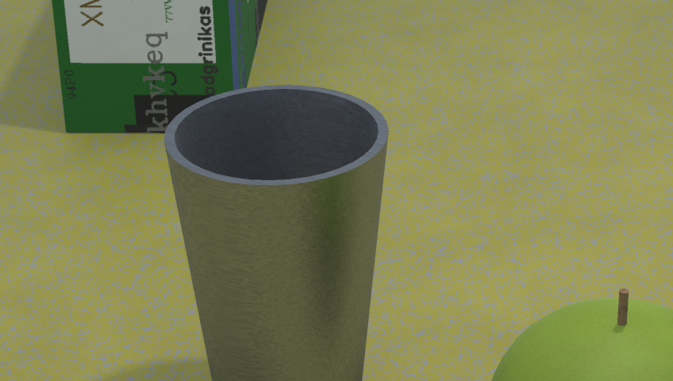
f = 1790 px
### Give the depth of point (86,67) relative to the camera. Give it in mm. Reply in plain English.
725 mm, roughly.

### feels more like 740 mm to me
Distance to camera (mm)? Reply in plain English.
Its depth is about 725 mm.

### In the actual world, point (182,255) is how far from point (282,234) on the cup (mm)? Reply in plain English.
It comes to 149 mm.

